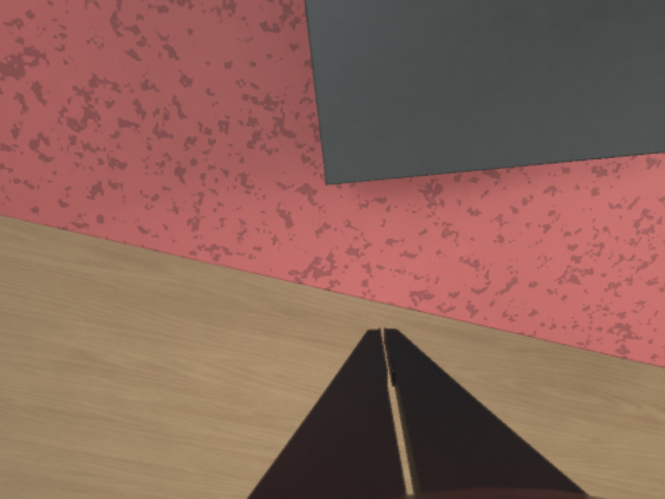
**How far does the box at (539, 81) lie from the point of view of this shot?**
14.6 cm.

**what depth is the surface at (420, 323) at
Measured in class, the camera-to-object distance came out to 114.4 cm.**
114.4 cm.

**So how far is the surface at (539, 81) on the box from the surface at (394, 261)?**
12.1 cm.

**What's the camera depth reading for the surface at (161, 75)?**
21 cm.

